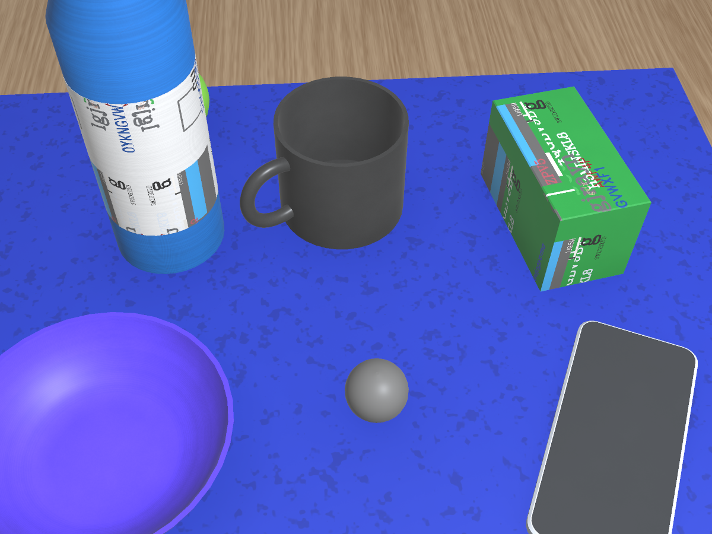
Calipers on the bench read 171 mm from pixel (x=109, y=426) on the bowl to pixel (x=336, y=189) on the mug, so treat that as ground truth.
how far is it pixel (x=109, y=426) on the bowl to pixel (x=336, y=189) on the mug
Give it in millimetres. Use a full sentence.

Measured in 3D, the distance from pixel (x=109, y=426) on the bowl to pixel (x=336, y=189) on the mug is 171 millimeters.

